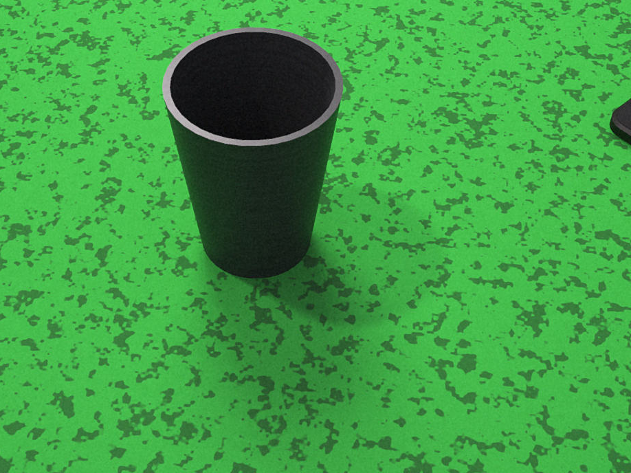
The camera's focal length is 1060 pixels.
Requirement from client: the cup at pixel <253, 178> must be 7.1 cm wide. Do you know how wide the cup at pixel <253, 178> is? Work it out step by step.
Distance ≈ 42.2 cm
Edges: (173, 134), (326, 167)
Size in pixels = √((326 - 173)² + (167 - 134)²) = 157 px
True size = distance · size in pixels / focal length = 42.2 · 157 / 1060 = 6.3 cm
